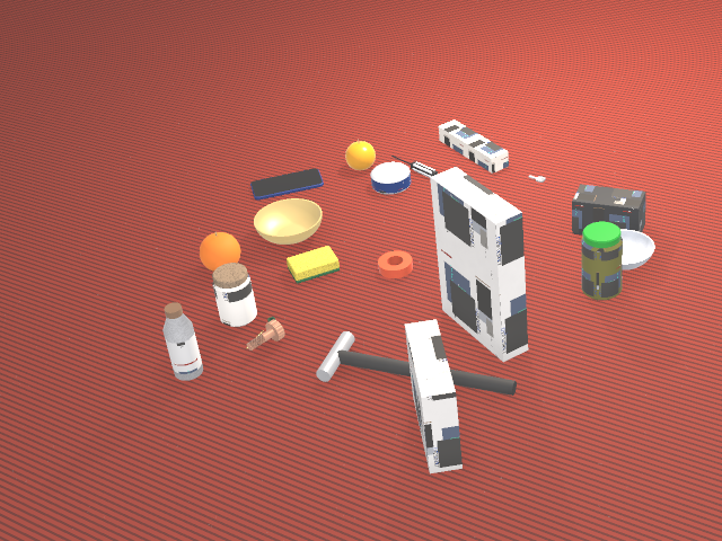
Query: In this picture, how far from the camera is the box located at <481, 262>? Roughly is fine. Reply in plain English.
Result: Seen from the camera, the box located at <481, 262> lies at a depth of 7 feet.
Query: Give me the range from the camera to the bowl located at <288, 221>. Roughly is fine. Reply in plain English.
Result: The distance from the camera to the bowl located at <288, 221> is 8 feet.
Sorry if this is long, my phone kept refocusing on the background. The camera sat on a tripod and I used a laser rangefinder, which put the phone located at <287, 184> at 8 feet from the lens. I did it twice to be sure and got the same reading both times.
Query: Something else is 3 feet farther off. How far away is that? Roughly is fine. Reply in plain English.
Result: That comes to 11 feet.
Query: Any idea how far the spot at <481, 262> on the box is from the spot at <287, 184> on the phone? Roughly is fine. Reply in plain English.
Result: Measured in 3D, the distance from the spot at <481, 262> on the box to the spot at <287, 184> on the phone is 2 feet.
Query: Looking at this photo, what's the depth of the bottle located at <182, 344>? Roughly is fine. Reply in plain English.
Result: The bottle located at <182, 344> sits 6 feet from the camera.
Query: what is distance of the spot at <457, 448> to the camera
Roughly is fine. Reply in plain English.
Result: Seen from the camera, the spot at <457, 448> lies at a depth of 6 feet.
